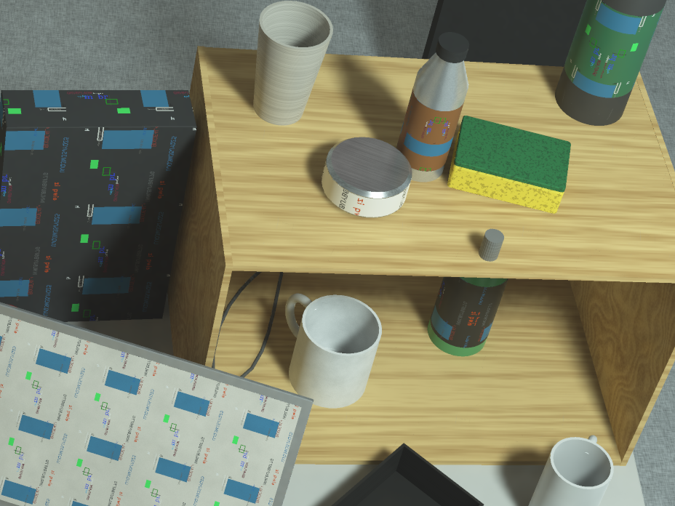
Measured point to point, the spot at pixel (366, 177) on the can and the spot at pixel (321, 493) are 0.36 m apart.
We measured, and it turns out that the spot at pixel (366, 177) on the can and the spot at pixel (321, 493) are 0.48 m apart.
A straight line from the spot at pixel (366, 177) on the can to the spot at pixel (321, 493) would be 0.48 m long.
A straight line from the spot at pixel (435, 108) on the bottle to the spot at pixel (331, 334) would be 0.49 m long.
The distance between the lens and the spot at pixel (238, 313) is 2.93 m.
